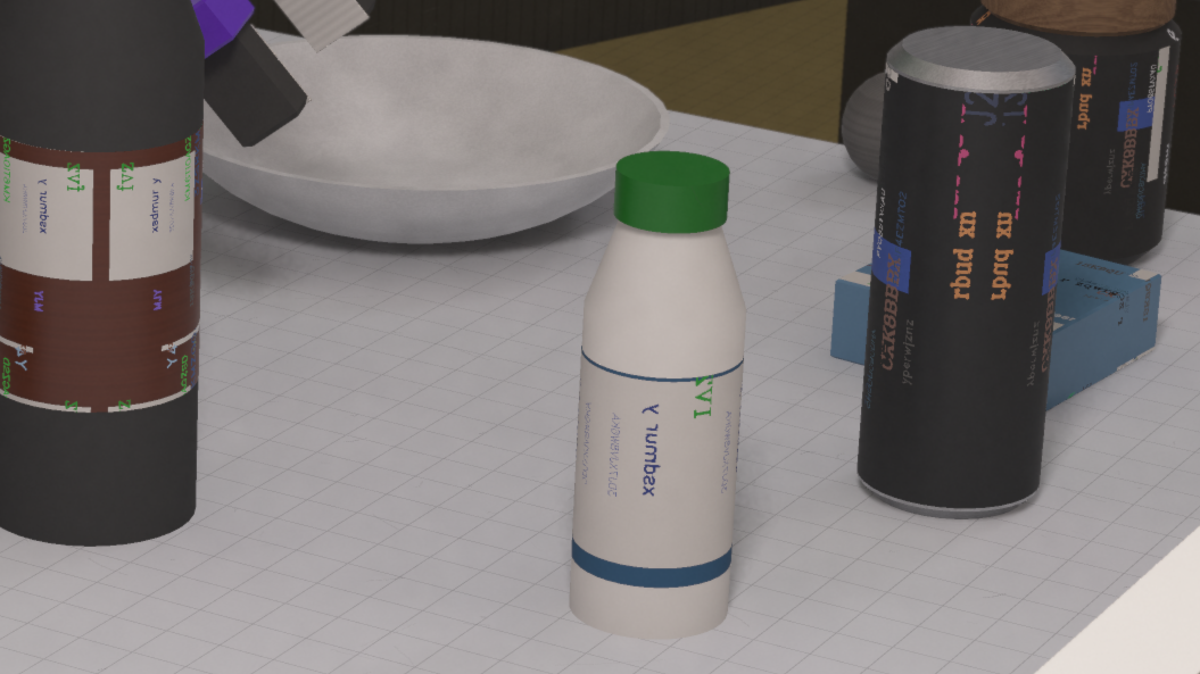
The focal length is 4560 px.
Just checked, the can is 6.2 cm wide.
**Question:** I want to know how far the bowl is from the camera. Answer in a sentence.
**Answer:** Seen from the camera, the bowl lies at a depth of 189.1 cm.

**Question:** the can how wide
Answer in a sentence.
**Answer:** The width across the can works out to 6.2 cm.

